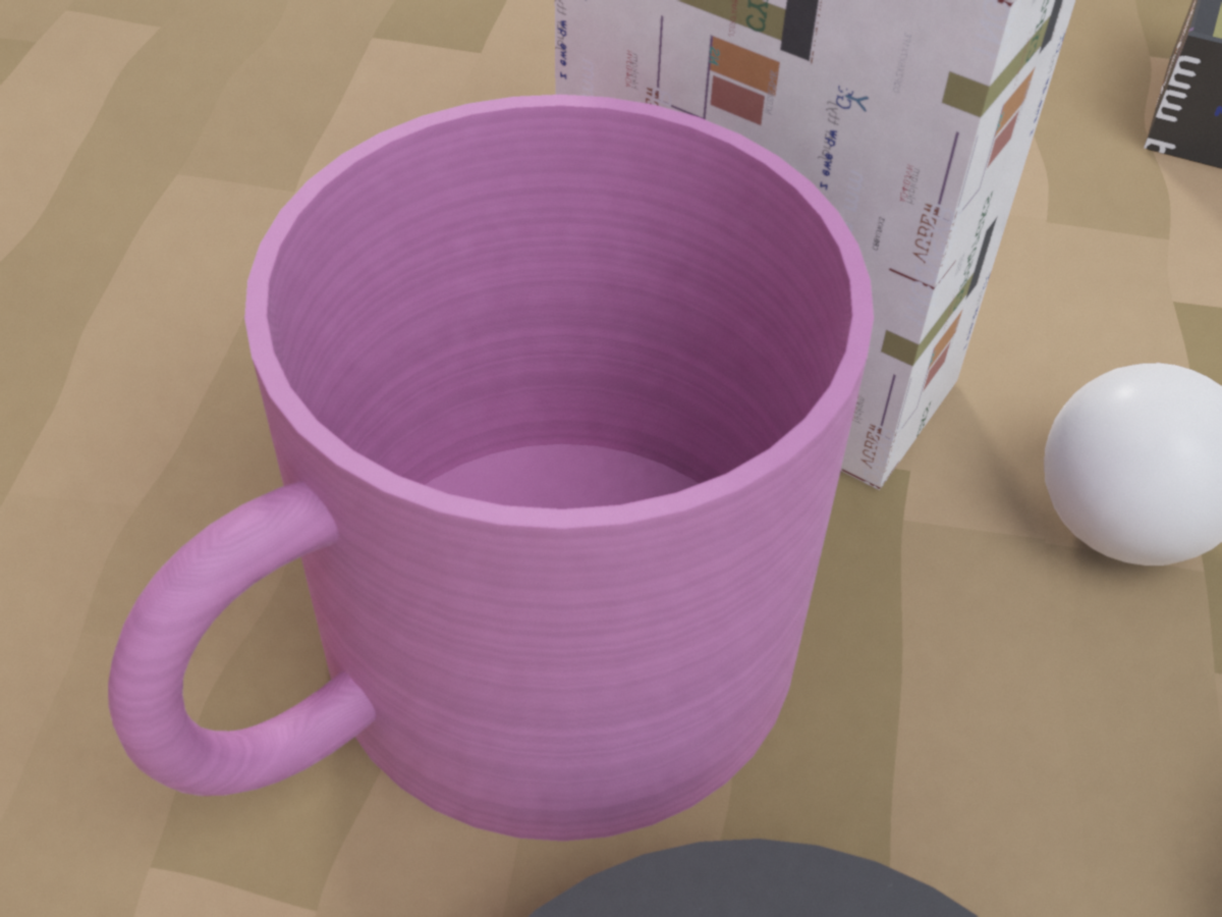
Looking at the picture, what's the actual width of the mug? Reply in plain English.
The mug has a width of 3.4 in.

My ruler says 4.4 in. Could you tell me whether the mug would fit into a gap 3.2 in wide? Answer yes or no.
no

